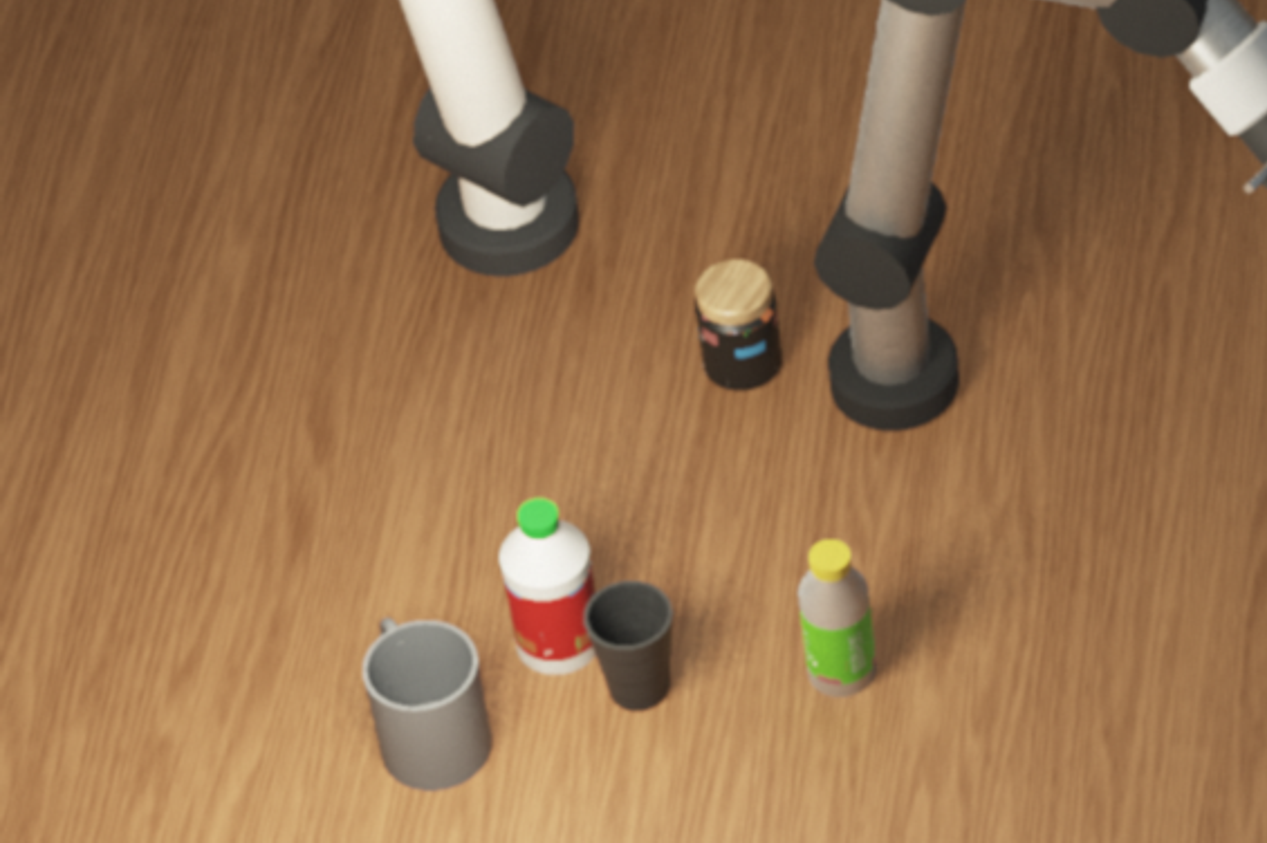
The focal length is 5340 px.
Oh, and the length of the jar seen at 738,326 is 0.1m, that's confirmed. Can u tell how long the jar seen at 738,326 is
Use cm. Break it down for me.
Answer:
Physical size = 10.0 cm (your figure)
No estimate is needed, so the answer is 10.0 cm.
